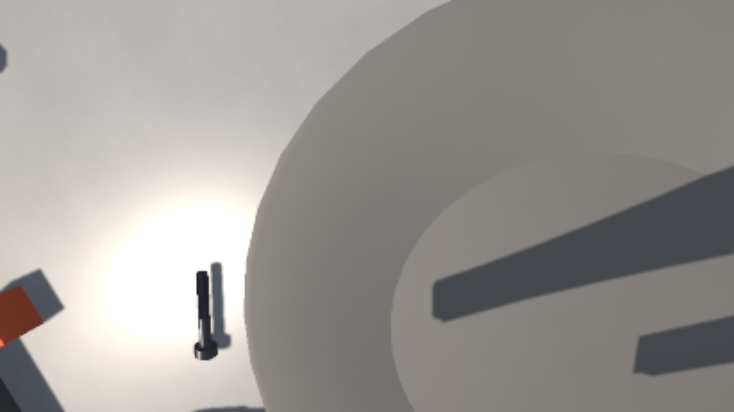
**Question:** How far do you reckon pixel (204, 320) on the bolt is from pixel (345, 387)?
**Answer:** about 6.5 cm

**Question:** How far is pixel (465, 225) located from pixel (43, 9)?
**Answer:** about 17.5 cm

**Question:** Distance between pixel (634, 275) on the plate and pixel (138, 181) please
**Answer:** about 18.8 cm

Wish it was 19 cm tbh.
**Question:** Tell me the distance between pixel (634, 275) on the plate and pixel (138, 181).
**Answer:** about 18.8 cm

